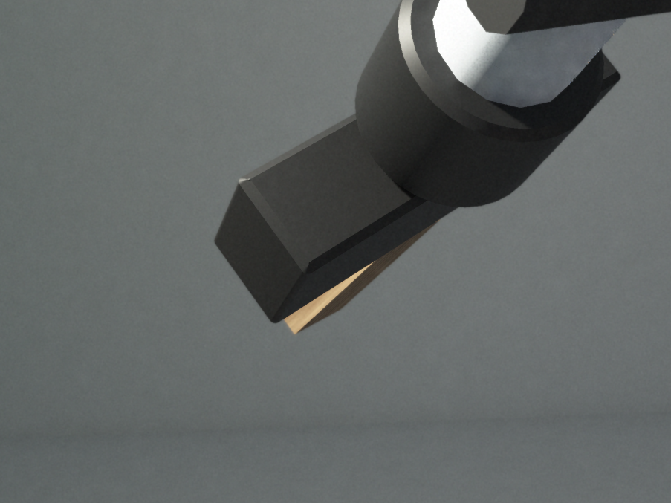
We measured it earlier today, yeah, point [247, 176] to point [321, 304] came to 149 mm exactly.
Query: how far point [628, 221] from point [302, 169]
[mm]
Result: approximately 2772 mm
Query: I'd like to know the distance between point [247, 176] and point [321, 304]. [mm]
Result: 149 mm
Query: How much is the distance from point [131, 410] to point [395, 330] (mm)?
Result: approximately 849 mm
